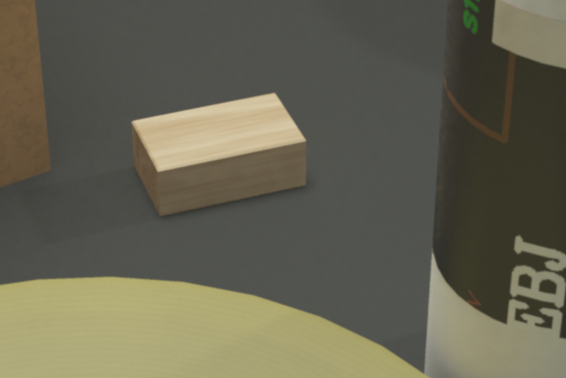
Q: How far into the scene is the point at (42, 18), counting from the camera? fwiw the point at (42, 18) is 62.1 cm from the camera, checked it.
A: 62.1 cm.
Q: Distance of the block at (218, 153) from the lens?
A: ~52.7 cm.
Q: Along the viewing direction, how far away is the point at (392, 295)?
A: ~50.2 cm.
